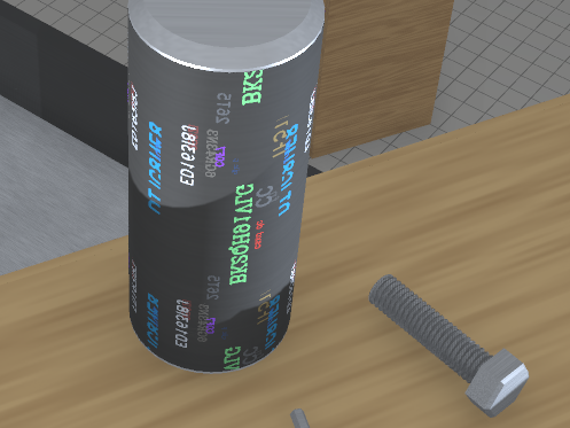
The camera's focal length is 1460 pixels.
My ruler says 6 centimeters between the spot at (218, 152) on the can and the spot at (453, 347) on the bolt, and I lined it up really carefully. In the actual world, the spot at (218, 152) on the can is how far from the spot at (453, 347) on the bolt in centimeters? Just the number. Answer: 6
